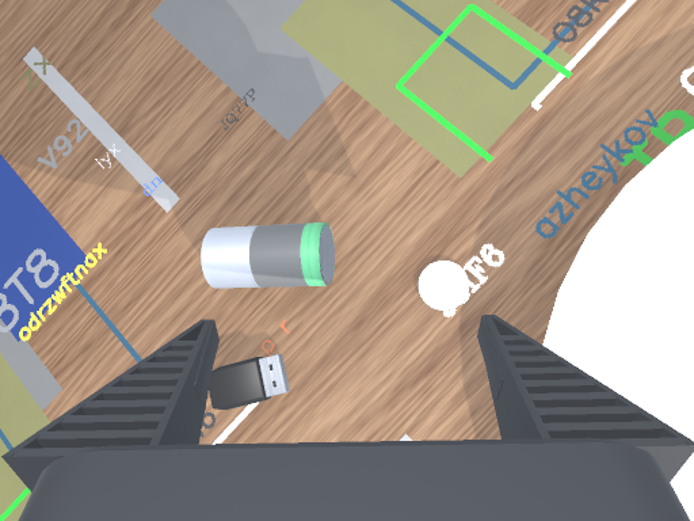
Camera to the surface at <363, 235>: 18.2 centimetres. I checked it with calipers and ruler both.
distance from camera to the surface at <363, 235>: 18.2 centimetres
